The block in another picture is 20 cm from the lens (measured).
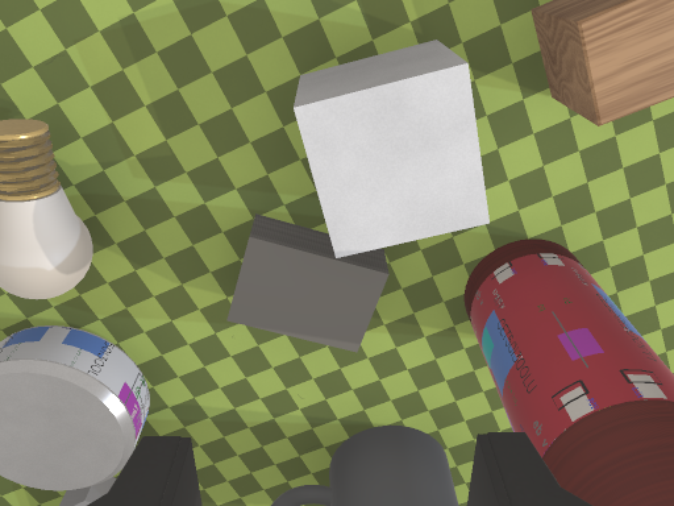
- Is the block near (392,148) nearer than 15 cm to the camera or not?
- no
